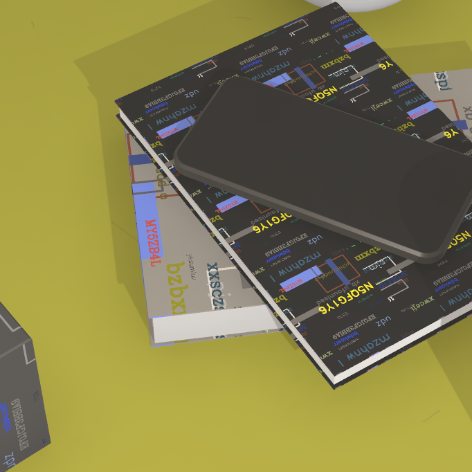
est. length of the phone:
0.149m
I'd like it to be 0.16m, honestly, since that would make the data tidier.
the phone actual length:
0.149m
